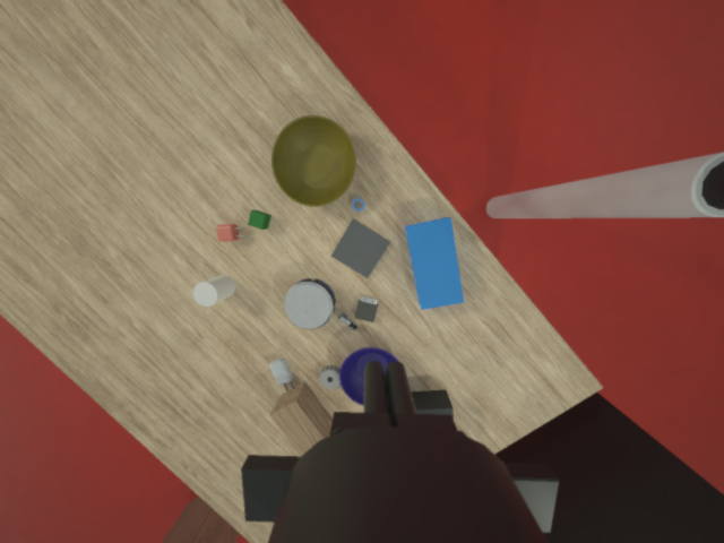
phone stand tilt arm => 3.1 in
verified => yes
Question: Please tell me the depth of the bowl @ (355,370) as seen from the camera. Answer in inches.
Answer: ~19.1 in.

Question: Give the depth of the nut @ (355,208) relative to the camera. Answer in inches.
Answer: ~16.7 in.

